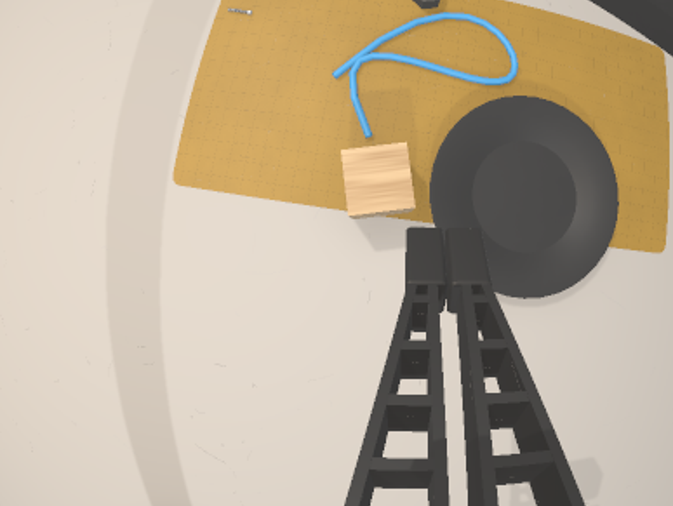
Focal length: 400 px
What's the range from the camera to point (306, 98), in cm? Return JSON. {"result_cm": 32.2}
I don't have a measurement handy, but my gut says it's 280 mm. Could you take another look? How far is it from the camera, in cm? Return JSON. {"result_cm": 32.2}
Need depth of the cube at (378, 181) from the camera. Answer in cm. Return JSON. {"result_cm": 27.1}
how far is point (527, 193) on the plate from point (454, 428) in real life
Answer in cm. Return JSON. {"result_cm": 21.2}
